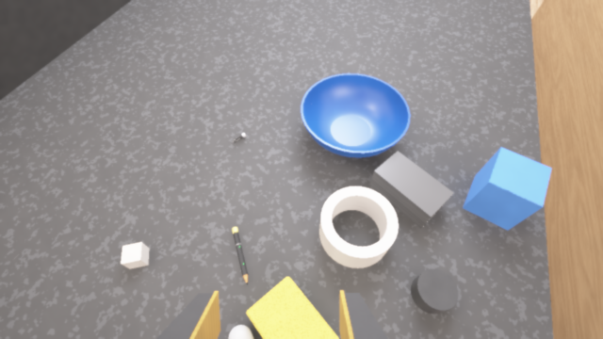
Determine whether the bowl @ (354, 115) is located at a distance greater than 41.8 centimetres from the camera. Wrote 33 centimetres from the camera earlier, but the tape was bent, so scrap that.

Yes

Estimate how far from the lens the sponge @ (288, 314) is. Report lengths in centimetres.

35.4

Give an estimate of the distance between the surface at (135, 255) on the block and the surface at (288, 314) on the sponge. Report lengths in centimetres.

22.2

